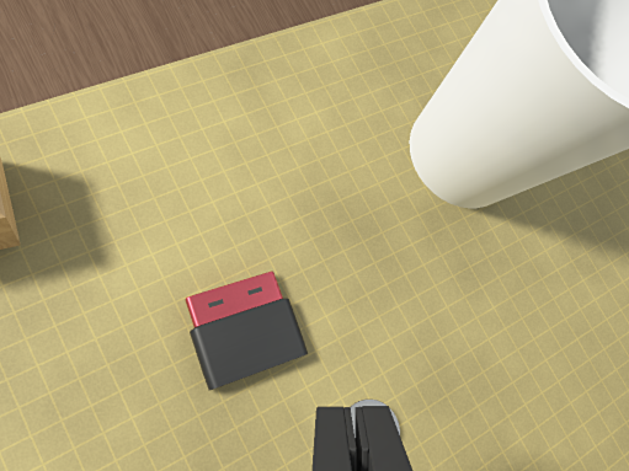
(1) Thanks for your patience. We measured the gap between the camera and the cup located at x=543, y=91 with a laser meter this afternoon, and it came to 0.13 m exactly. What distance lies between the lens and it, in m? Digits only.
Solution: 0.13
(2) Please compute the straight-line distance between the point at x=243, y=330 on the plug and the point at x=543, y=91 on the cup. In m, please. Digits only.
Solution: 0.09
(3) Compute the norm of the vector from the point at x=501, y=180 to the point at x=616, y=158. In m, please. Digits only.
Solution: 0.08
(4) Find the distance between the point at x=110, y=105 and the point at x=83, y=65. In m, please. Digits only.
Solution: 0.76
